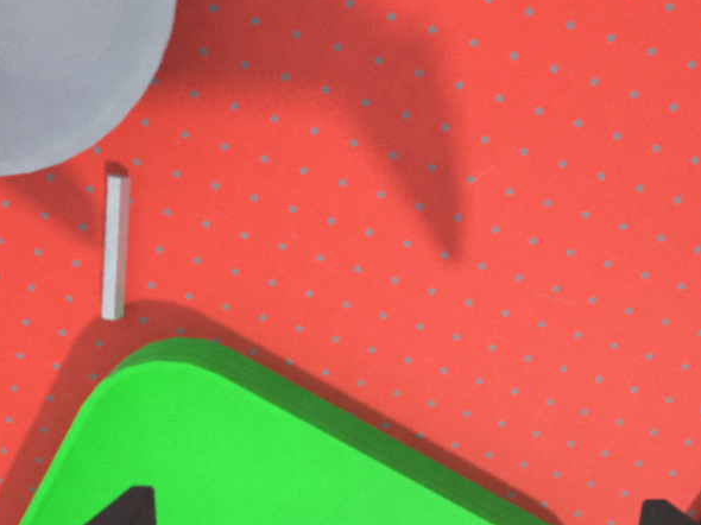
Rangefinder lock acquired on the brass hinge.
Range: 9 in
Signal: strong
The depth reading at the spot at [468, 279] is 7 in.
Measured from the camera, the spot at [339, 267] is 7 in away.
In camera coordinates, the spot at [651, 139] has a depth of 6 in.
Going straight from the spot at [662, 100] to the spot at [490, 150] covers 2 in.
